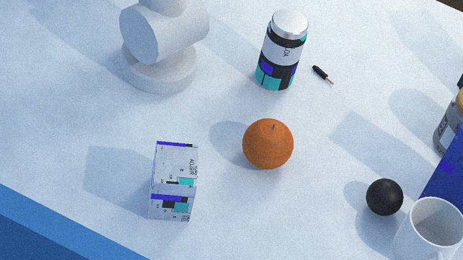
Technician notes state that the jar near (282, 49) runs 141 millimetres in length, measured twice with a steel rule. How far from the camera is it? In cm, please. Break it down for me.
Actual span = 14.1 cm, as given
Opposite edges: (268, 88), (294, 10)
Span in pixels = sqrt((294 - 268)**2 + (88 - 10)**2) = 82 px
Focal length ~ 790 px
Distance = focal length * actual span / span in pixels = 790 * 14.1 / 82 = 135.8 cm
